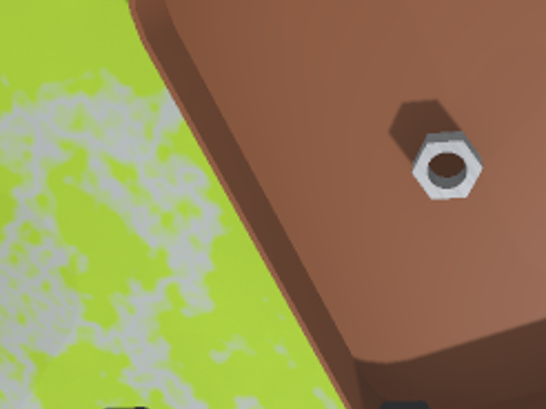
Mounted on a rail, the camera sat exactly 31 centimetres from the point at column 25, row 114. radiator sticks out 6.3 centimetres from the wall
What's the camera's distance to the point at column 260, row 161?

29 centimetres

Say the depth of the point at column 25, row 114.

31 centimetres

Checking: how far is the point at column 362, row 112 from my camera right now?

27.3 centimetres

